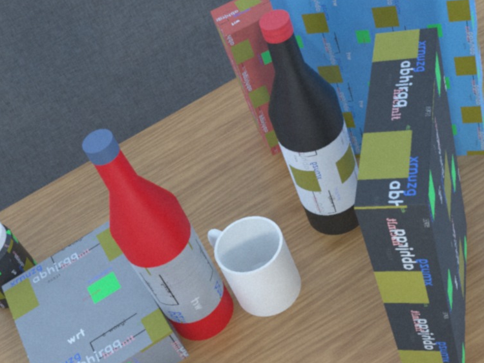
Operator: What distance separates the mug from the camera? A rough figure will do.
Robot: 38 inches
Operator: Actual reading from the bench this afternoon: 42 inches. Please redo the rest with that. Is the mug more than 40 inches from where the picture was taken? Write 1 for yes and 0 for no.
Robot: 1
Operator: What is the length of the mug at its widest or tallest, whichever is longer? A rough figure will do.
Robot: 5 inches
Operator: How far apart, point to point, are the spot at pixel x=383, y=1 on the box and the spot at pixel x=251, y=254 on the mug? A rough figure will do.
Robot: 14 inches
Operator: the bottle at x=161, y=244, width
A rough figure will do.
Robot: 3 inches
